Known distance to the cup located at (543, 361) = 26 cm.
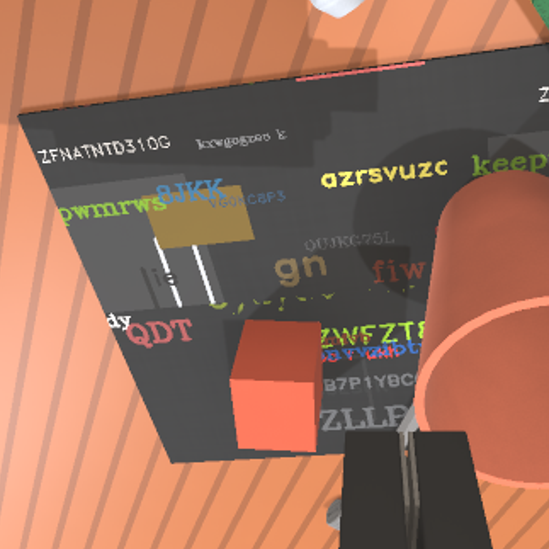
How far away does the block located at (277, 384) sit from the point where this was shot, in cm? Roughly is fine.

30

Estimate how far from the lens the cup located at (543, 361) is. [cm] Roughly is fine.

26

